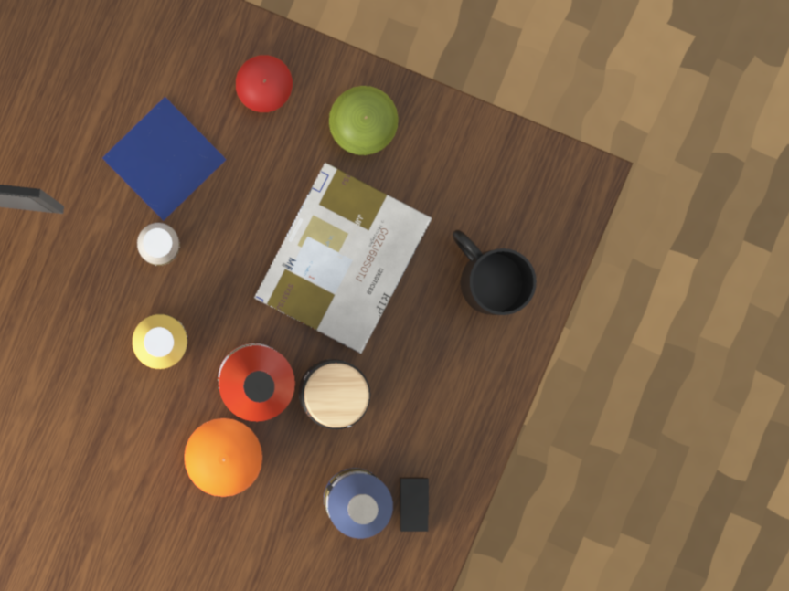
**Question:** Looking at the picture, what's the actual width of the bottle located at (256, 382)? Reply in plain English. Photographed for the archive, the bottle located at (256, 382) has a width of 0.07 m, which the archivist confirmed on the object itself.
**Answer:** The bottle located at (256, 382) has a width of 0.07 m.

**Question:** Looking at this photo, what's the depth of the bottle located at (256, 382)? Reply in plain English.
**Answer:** The distance from the camera to the bottle located at (256, 382) is 2.29 m.

